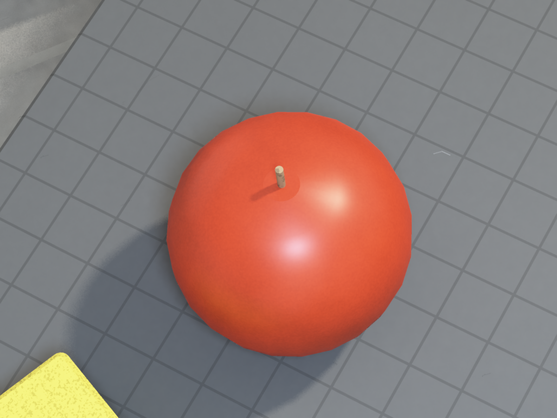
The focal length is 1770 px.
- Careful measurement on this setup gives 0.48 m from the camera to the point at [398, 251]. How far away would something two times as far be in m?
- 0.96 m
